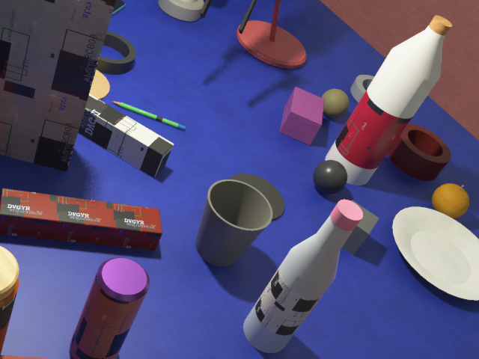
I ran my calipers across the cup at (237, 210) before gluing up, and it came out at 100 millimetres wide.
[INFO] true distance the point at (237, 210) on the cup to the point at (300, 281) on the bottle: 252 millimetres
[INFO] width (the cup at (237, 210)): 100 millimetres
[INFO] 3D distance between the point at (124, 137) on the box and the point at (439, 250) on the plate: 679 millimetres
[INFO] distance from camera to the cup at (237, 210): 1108 millimetres
